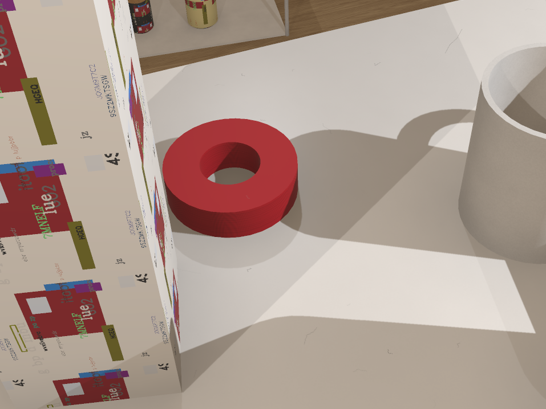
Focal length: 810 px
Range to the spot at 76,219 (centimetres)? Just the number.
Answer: 26.8
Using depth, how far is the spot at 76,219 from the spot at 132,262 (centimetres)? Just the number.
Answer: 2.9
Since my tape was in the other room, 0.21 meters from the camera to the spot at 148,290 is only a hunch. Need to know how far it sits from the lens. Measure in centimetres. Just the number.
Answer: 29.9
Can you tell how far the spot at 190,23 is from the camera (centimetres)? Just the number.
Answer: 213.5
